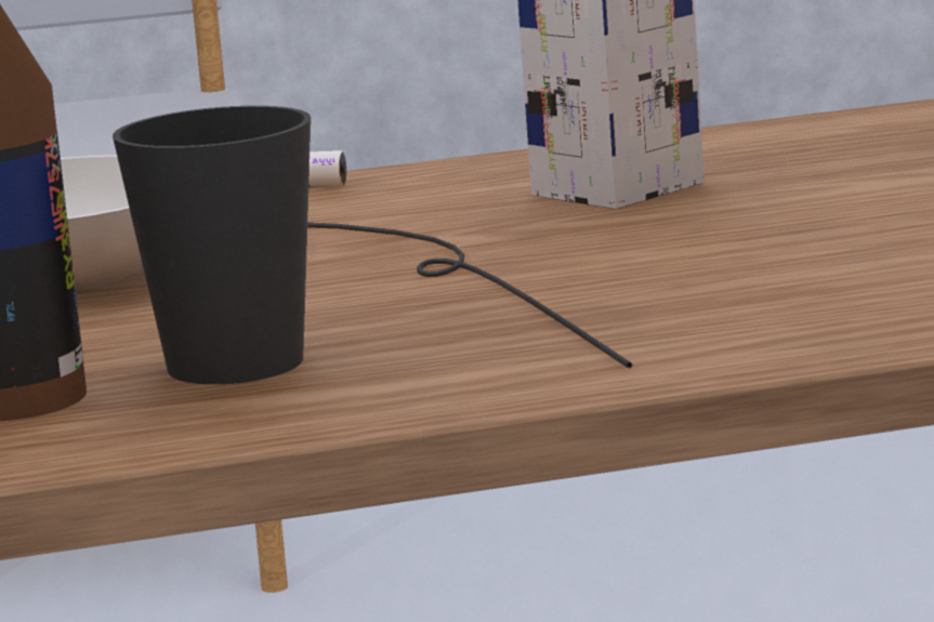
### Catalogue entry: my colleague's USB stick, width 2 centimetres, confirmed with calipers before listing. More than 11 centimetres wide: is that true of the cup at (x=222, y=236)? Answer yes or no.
no

